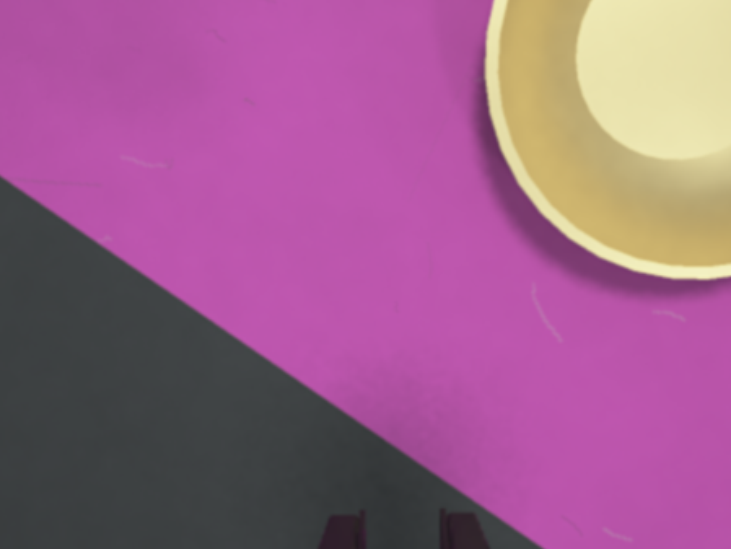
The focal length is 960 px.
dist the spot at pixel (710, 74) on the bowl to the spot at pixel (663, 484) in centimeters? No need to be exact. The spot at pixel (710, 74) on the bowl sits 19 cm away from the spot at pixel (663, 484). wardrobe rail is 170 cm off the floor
19
